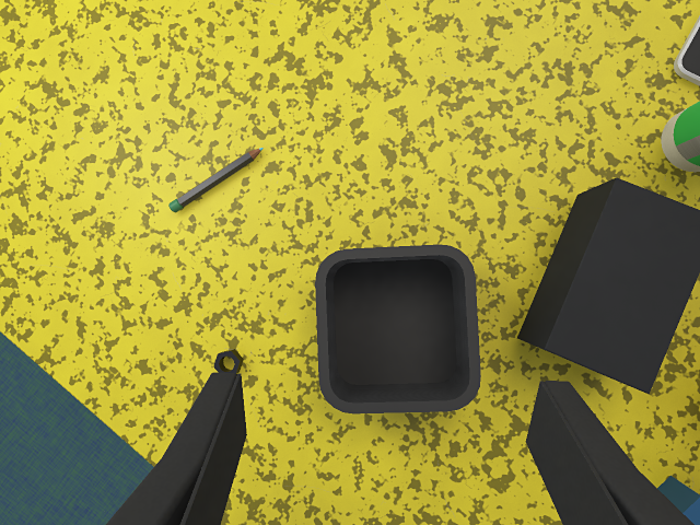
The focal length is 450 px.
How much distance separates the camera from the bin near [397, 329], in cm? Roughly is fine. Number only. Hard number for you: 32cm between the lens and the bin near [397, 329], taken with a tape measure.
32
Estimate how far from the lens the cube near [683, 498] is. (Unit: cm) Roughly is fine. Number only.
29
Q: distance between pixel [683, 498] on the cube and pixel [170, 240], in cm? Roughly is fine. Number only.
39
